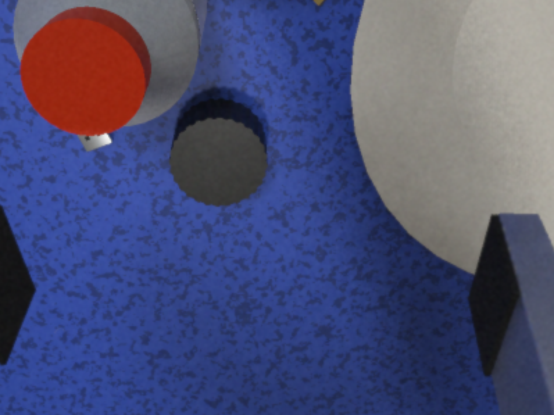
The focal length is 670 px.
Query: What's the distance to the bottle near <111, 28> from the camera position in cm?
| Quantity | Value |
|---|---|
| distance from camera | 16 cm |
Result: 16 cm.
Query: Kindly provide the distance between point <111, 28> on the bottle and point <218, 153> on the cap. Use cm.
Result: 11.4 cm.
